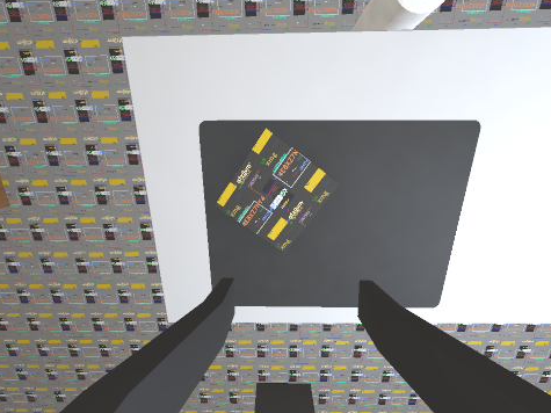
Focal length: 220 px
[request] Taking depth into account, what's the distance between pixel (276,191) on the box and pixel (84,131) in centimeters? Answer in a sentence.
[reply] I get 129.2 cm.
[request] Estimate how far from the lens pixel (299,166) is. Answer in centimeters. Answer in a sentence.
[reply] I'd estimate 37.4 cm.
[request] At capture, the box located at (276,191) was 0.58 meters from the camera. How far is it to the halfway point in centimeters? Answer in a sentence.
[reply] Going by the figure you gave, it's 29 cm.
